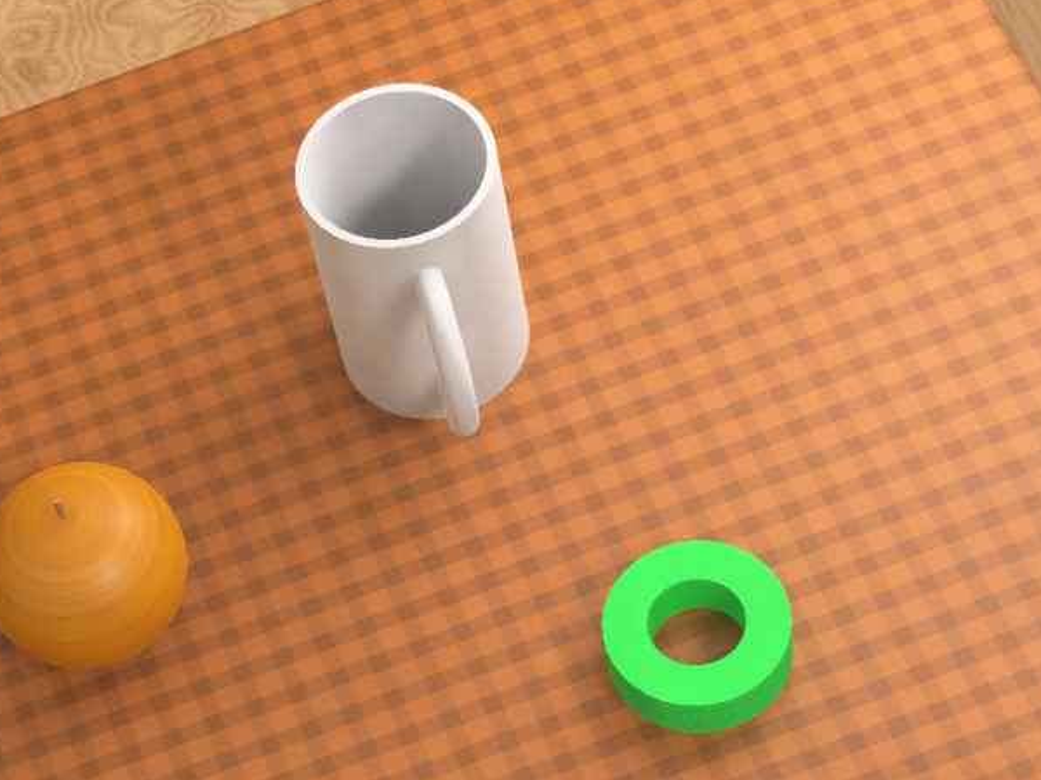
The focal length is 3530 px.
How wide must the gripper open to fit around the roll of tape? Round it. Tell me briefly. About 6 cm across.
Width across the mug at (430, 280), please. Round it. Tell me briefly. Looks like 6 cm.
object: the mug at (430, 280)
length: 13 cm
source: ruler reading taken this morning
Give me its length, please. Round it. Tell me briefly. 13 cm end to end.
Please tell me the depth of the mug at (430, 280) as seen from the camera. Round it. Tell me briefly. It's 124 cm away.
